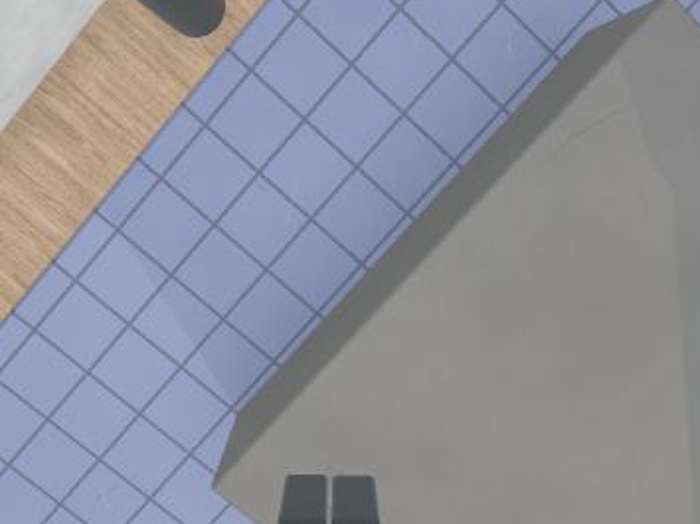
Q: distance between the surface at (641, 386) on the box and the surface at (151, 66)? 106cm.
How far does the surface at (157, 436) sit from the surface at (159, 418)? 0.7cm.
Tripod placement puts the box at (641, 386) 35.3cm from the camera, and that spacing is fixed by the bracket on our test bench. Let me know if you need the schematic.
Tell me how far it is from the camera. 35.3cm.
